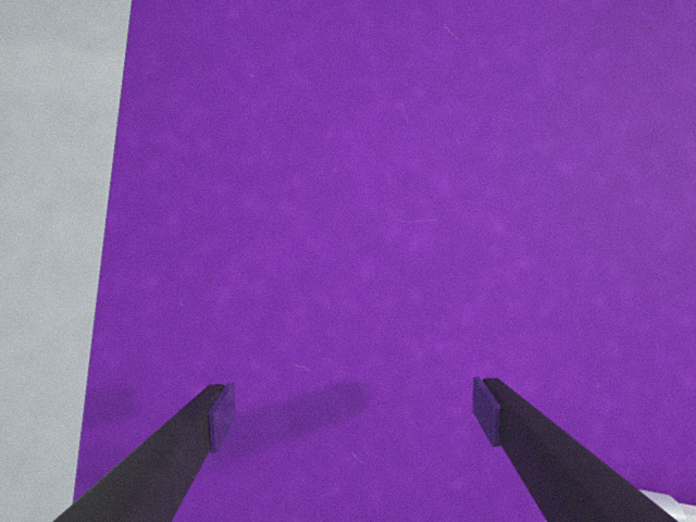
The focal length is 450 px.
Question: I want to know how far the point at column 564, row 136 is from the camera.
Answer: The depth is 6 inches.

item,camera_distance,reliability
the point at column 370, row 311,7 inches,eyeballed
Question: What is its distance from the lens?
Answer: I'd say 6.4 inches.

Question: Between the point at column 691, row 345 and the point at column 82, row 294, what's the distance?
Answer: It comes to 47.6 inches.

